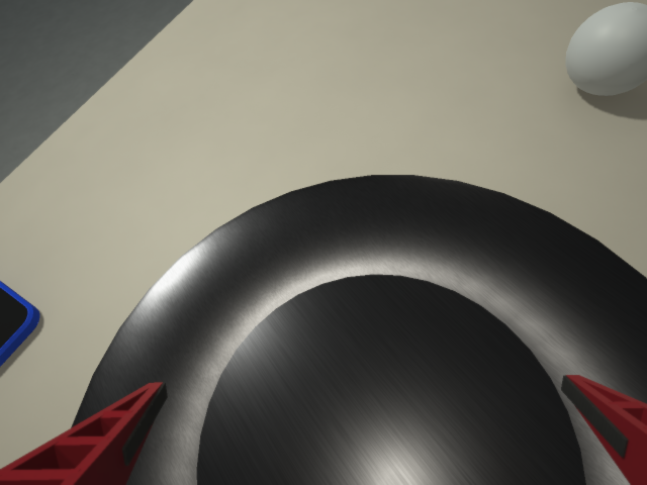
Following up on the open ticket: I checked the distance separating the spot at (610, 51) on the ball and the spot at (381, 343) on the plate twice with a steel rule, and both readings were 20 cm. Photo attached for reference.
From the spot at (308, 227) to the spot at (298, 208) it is 1.4 cm.
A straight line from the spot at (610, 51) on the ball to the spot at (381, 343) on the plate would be 20 cm long.
